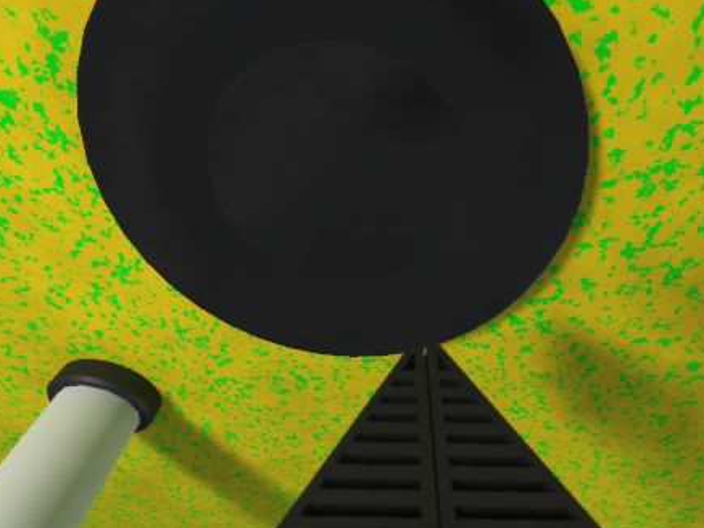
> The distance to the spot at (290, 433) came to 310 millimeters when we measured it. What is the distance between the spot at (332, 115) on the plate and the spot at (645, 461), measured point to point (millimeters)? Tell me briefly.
330 millimeters
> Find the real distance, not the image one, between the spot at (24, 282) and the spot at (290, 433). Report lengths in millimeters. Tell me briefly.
I get 192 millimeters.
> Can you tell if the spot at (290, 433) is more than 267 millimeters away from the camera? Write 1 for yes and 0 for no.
1
